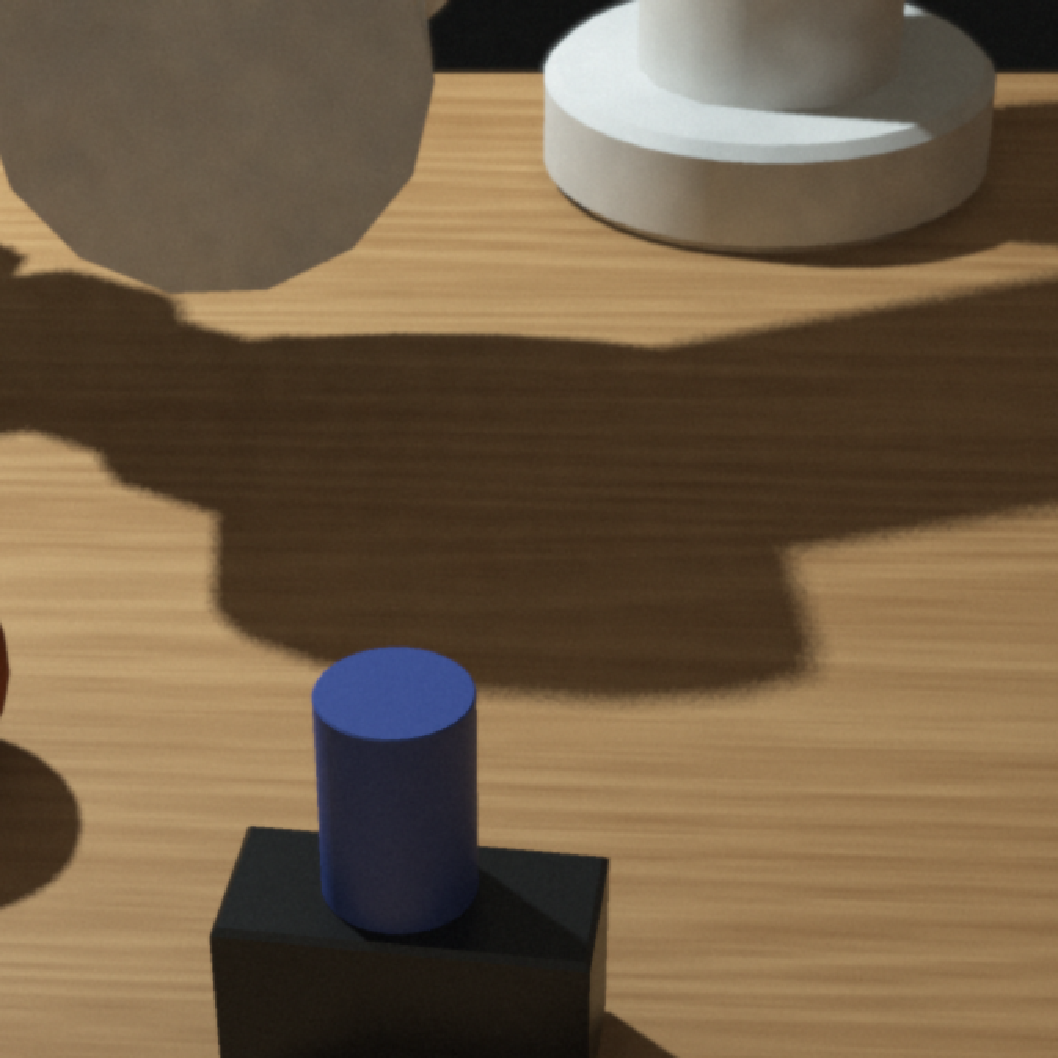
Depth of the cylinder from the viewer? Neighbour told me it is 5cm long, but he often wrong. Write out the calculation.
Real size ~ 5.3 cm
Edges: (394, 647), (397, 933)
Size in pixels = sqrt((397 - 394)**2 + (933 - 647)**2) = 286 px
Focal length ~ 2660 px
Distance from the camera = focal length * real size / size in pixels = 2660 * 5.3 / 286 = 49.3 cm
